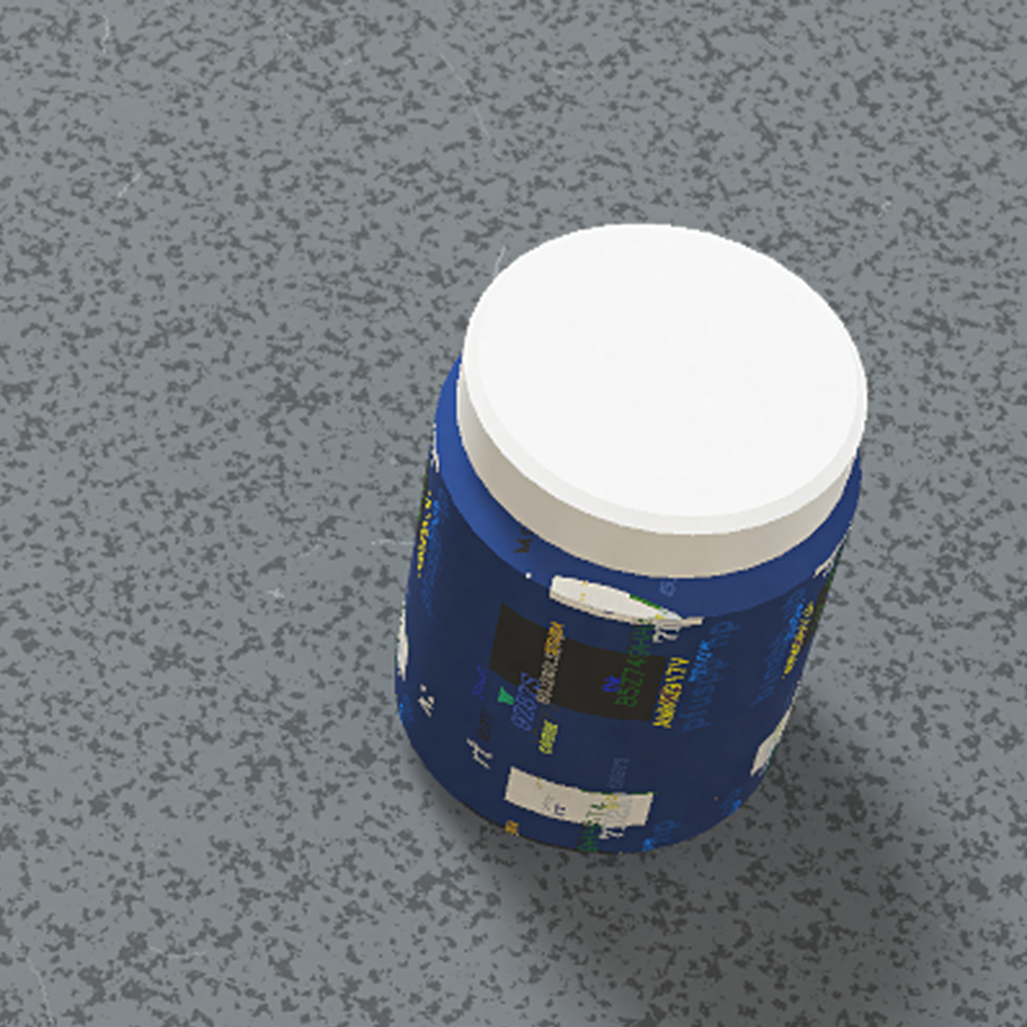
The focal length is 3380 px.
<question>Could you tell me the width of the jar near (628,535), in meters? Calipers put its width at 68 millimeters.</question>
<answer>It's 0.068 meters.</answer>
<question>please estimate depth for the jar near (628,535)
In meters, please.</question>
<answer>The camera is 0.518 meters from the jar near (628,535).</answer>
